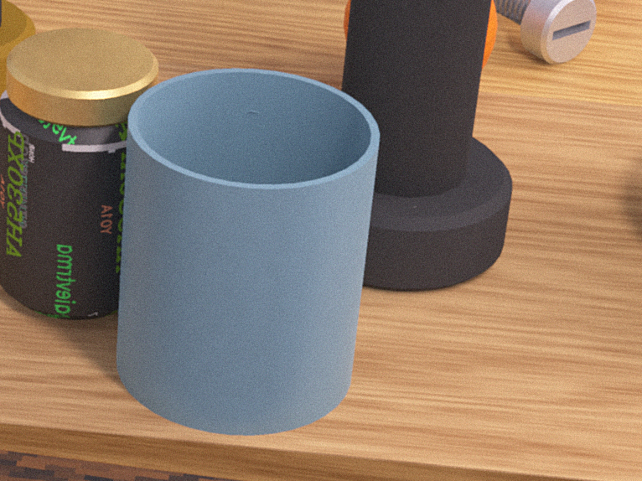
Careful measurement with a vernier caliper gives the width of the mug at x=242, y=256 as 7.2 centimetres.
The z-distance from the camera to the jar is 65.7 centimetres.
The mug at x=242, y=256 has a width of 7.2 centimetres.
